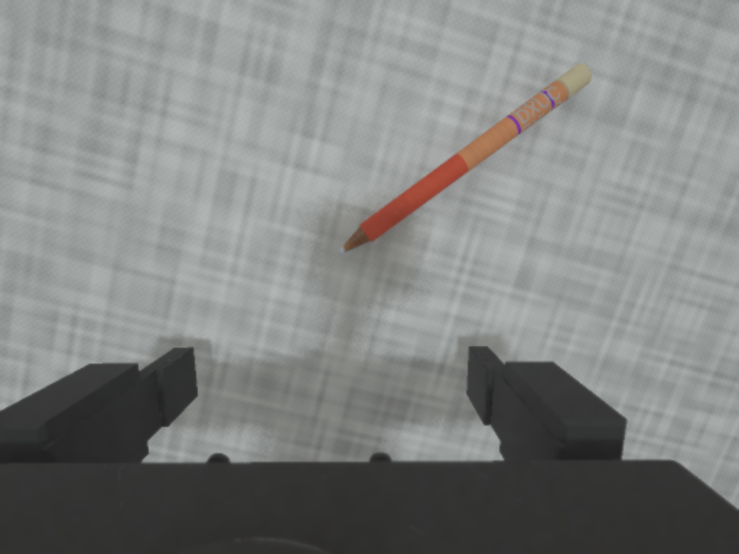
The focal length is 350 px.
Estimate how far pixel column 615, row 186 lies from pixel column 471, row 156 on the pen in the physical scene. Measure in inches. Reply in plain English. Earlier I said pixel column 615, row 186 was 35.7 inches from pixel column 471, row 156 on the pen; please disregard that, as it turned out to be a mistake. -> Somewhere around 2.7 inches.
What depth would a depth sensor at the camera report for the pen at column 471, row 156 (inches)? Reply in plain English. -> The pen at column 471, row 156 sits about 5.5 inches away.
